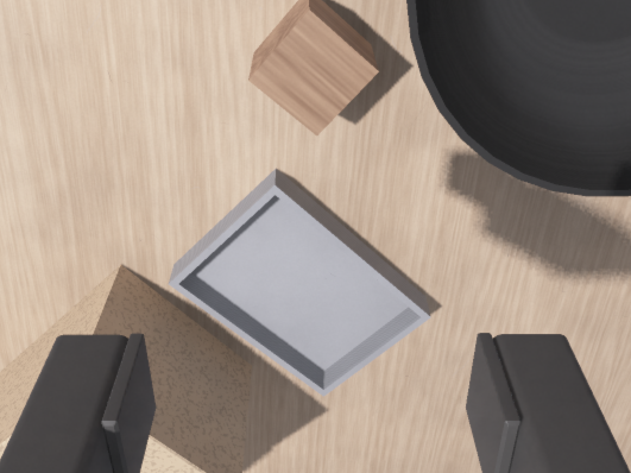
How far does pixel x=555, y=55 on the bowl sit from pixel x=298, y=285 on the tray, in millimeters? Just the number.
160
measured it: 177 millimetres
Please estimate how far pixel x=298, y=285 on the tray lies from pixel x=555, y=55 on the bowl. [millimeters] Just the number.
177
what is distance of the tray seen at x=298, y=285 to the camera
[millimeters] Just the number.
389
